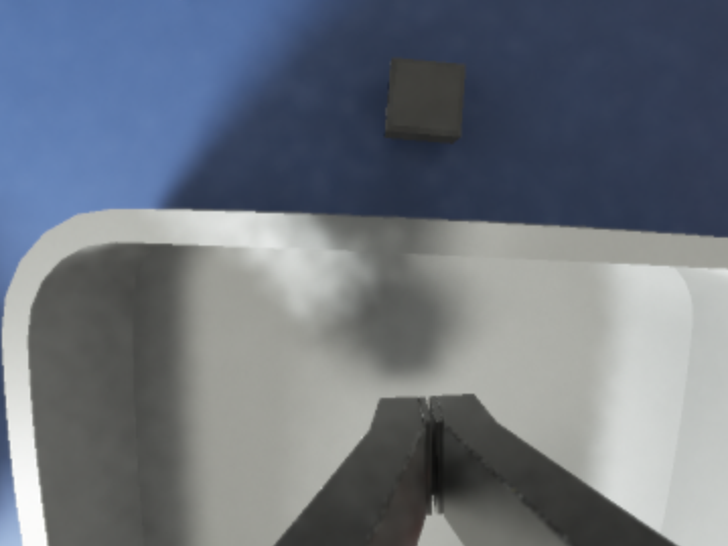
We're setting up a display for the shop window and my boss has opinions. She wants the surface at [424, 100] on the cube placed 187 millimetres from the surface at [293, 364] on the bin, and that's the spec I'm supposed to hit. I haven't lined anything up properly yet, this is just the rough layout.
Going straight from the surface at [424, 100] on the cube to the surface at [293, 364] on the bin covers 84 millimetres.
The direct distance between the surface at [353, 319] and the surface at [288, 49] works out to 82 millimetres.
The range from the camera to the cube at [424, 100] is 168 millimetres.
